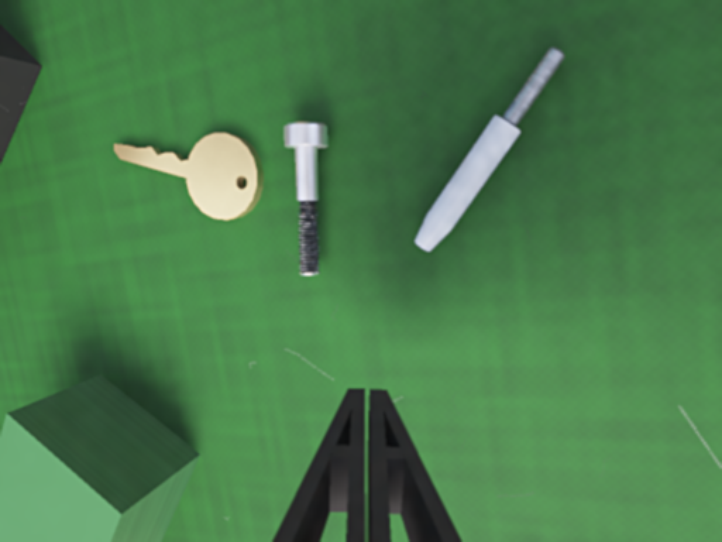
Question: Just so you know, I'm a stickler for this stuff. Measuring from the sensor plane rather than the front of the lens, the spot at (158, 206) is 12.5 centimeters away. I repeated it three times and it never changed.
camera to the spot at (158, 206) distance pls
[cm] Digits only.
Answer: 12.5

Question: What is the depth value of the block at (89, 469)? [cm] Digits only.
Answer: 11.5

